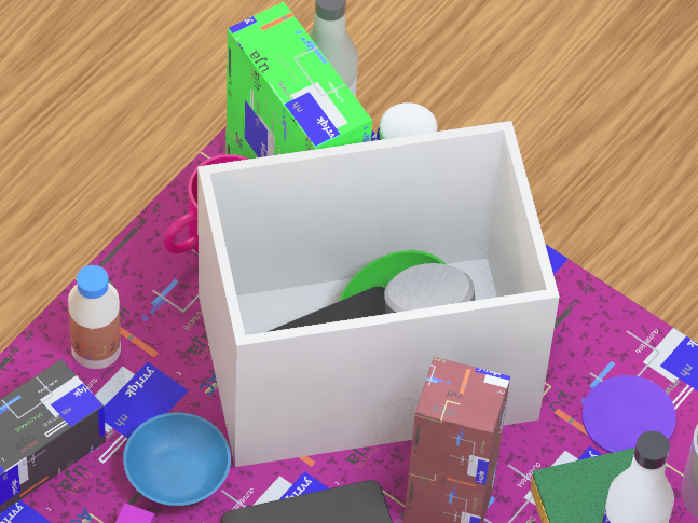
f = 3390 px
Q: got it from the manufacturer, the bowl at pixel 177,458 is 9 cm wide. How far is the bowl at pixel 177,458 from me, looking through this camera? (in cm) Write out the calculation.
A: Real span ≈ 9.0 cm (given)
Opposite edges: (123, 459), (230, 459)
Span in pixels = 230 − 123 = 107 px
Depth = focal length × real span ÷ span in pixels = 3390 × 9.0 ÷ 107 = 285.1 cm
